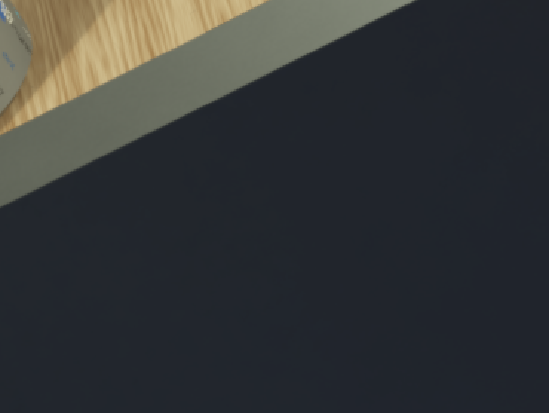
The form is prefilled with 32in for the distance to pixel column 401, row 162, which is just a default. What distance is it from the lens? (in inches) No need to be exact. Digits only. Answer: 26
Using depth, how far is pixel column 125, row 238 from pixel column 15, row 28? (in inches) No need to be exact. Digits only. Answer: 25
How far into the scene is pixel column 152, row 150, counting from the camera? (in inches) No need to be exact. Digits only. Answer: 26
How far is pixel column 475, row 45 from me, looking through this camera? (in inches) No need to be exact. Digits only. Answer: 26
